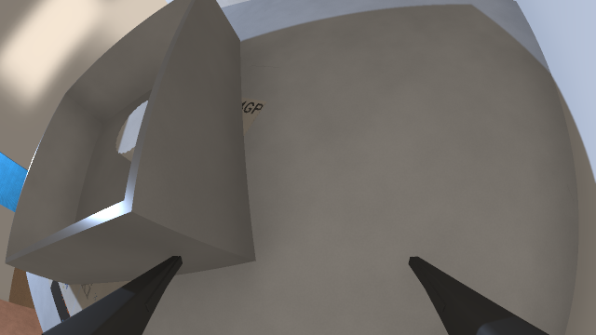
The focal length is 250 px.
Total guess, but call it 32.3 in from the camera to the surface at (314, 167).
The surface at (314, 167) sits 5.6 in from the camera.
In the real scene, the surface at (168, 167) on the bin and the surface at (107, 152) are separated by 9.2 in, point to point.
